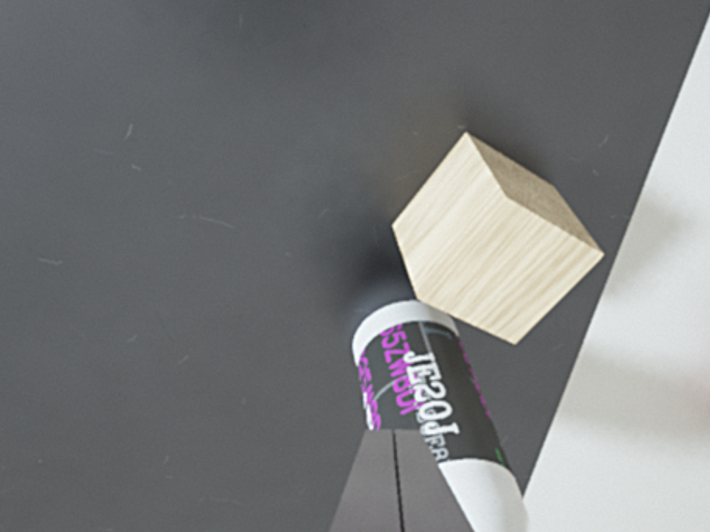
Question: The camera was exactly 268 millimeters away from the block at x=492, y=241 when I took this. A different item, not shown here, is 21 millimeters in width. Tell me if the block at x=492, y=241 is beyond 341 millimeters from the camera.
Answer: No

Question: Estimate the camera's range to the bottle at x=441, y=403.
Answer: 298 millimeters

